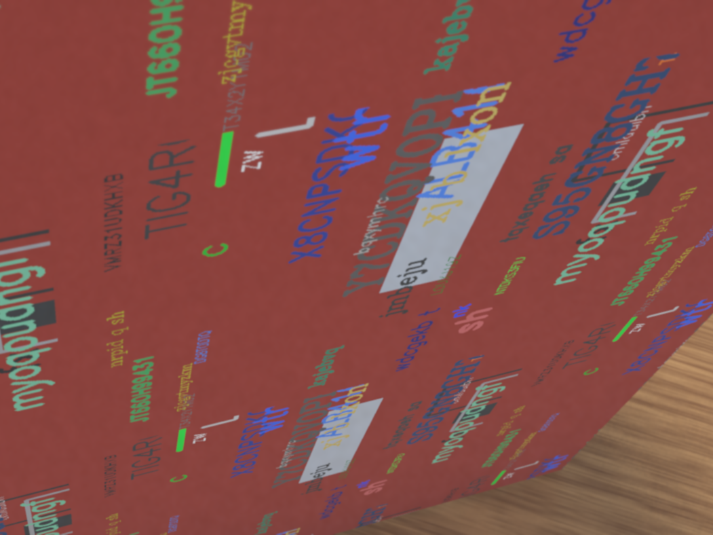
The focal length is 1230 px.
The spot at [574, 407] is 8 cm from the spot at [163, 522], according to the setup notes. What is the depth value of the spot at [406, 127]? Depth: 12.1 cm.
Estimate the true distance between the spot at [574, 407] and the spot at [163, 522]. I'll go with the given 8 cm.
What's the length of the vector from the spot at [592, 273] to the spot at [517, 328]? It comes to 1.6 cm.
